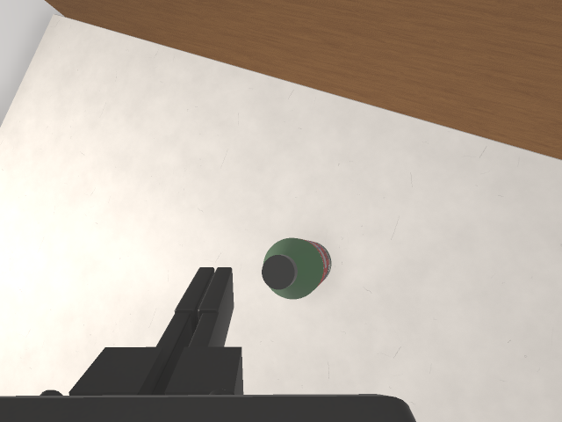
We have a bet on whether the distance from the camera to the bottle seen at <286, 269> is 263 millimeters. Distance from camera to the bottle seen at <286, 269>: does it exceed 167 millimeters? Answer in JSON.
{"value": true}
